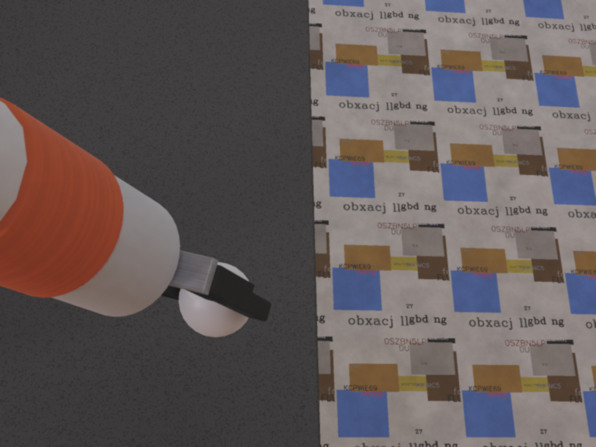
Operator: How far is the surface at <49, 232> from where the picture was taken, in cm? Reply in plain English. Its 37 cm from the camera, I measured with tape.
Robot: The camera is 37 cm from the surface at <49, 232>.
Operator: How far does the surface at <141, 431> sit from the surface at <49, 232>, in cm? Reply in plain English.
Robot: It comes to 47 cm.
